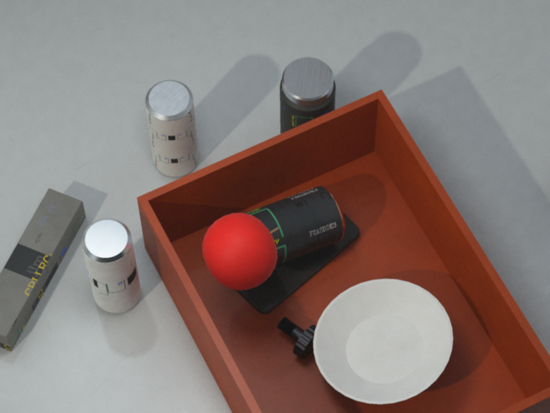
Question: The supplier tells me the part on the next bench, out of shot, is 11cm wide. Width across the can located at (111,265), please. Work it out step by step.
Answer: Depth ≈ 191.4 cm
Edge pixels: (87, 270), (135, 261)
Size in the image = √((135 − 87)² + (270 − 261)²) = 49 px
Focal length ≈ 1790 px
True size = depth × size in the image / focal length = 191.4 × 49 / 1790 = 5.2 cm
